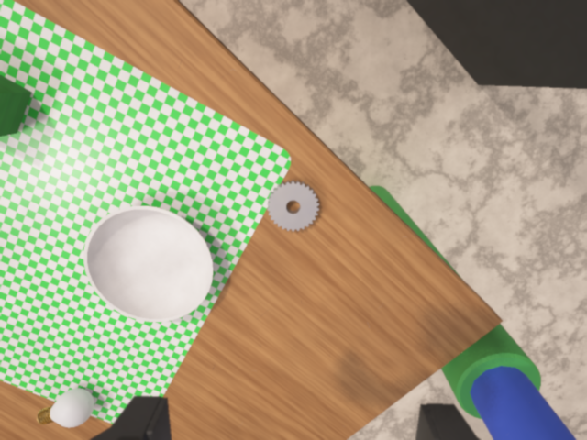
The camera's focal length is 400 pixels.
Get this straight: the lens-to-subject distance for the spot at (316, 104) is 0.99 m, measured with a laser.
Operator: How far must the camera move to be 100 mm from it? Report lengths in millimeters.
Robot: That comes to 890 mm.
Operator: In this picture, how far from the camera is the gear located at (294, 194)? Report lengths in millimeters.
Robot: The camera depth at the gear located at (294, 194) is 362 mm.
